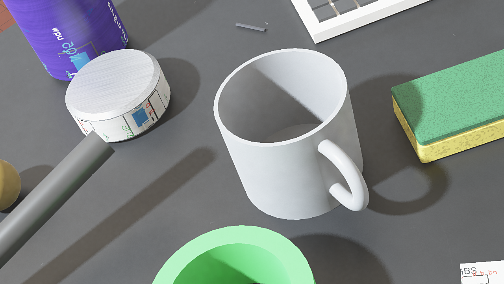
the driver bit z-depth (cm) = 64.1
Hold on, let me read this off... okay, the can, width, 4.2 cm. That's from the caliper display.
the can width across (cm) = 4.2
